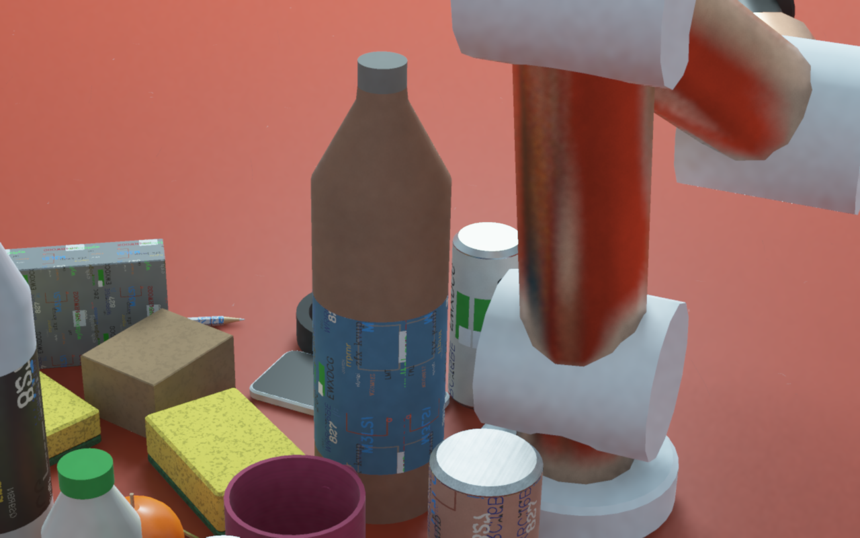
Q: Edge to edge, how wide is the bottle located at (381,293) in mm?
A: 86
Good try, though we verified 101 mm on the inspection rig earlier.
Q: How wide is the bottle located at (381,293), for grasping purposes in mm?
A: 101
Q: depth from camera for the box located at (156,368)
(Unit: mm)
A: 1340
